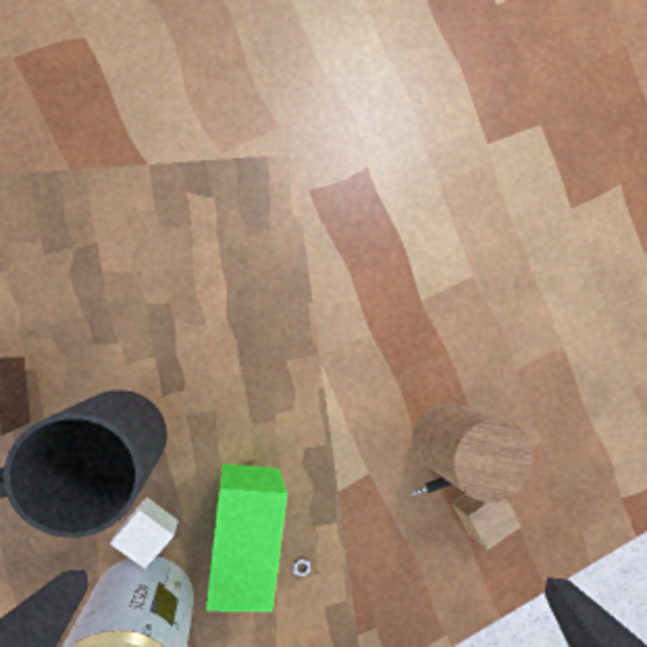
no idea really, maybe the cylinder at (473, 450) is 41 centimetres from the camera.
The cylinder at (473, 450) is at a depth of 33.7 centimetres.
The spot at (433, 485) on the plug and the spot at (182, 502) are 20.2 centimetres apart.
